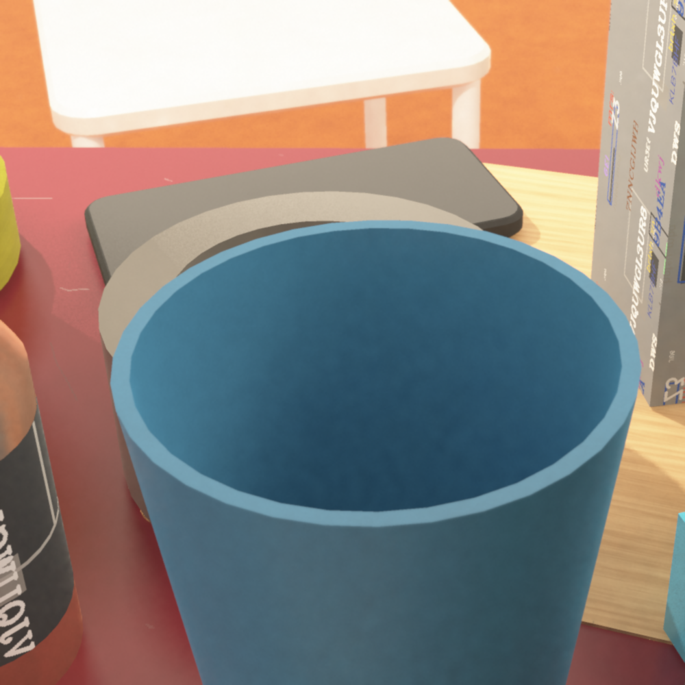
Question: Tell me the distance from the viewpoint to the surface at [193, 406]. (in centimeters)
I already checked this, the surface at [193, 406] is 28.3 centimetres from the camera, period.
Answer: 28.3

